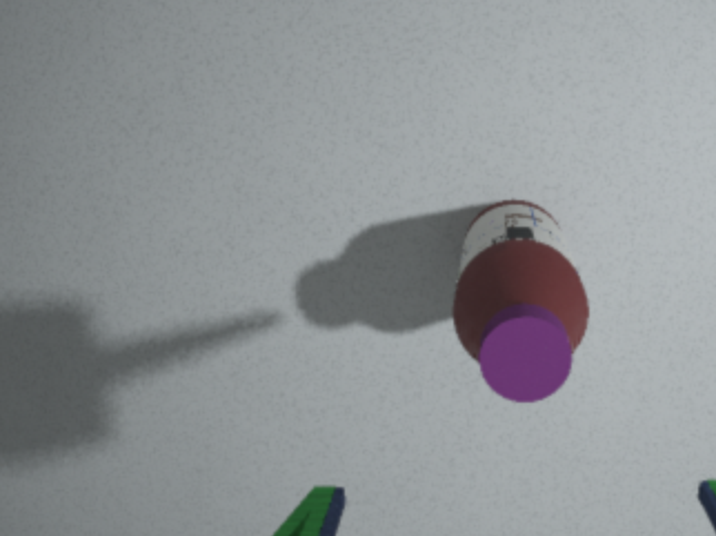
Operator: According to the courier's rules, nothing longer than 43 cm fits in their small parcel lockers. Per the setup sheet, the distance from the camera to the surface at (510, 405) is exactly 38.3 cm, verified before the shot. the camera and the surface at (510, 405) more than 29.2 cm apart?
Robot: Yes.
